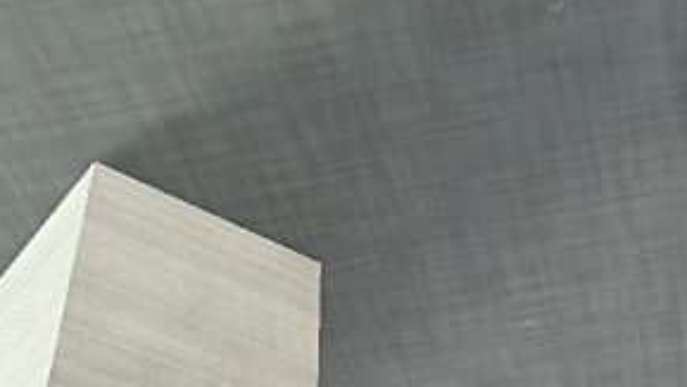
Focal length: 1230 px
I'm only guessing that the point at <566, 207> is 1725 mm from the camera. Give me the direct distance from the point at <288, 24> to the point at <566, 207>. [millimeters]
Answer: 55 mm.
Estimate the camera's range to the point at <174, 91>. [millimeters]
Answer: 175 mm.
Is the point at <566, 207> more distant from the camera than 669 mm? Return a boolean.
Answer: False
